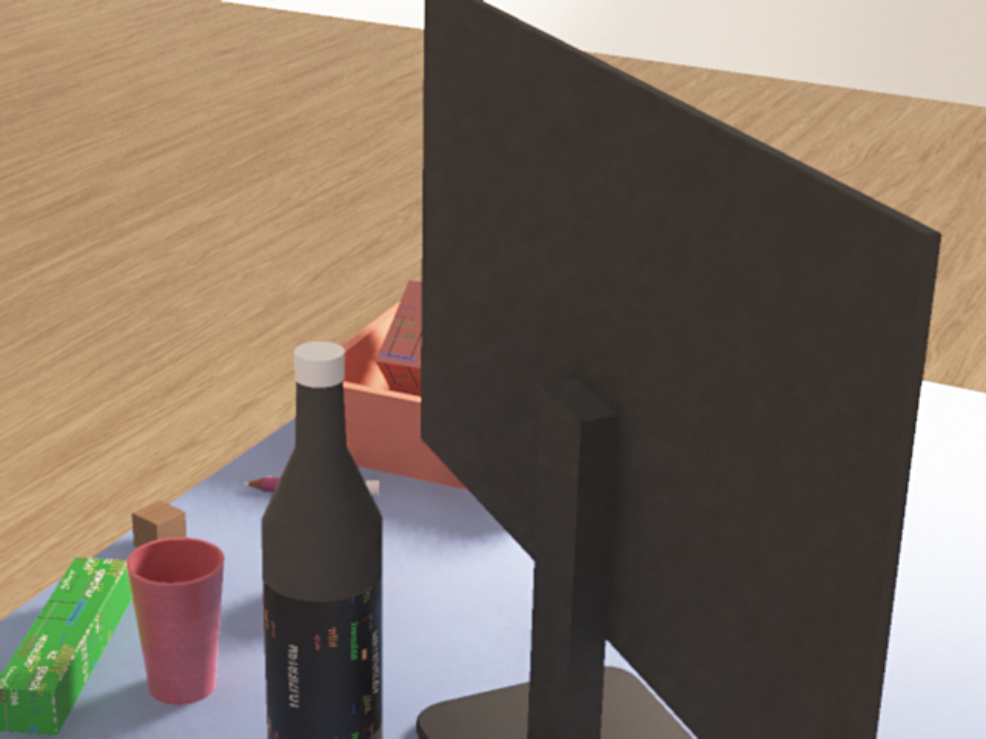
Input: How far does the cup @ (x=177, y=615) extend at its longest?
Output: That's around 4.6 in.
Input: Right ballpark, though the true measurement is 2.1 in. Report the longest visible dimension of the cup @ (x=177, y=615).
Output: 2.1 in.
